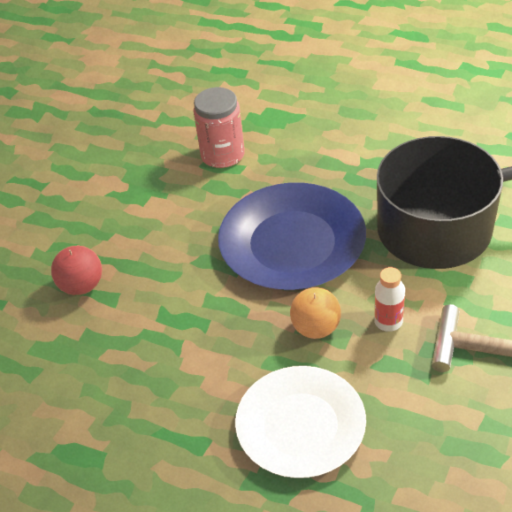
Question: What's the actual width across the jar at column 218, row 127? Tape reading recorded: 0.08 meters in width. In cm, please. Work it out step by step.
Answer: Real span ≈ 8.0 cm (as stated)
No estimate is needed, so the answer is 8.0 cm.
